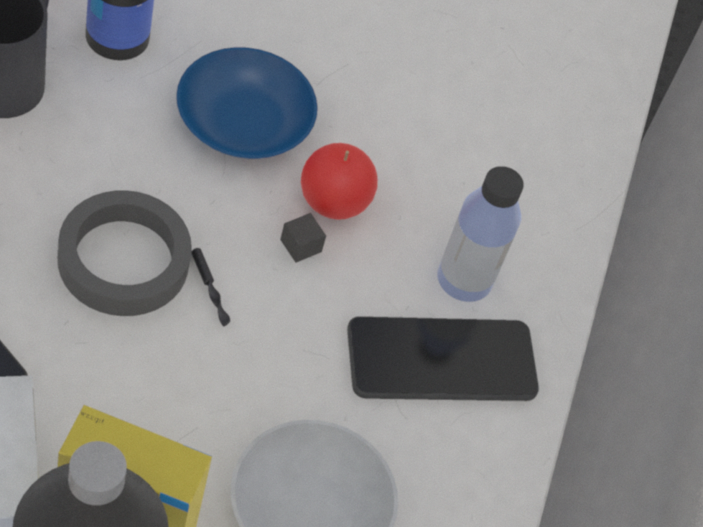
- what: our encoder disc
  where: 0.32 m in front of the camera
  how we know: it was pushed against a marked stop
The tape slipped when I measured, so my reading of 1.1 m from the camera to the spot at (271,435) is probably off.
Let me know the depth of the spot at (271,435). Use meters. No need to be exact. 1.3 m
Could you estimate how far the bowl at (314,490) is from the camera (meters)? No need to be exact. 1.3 m
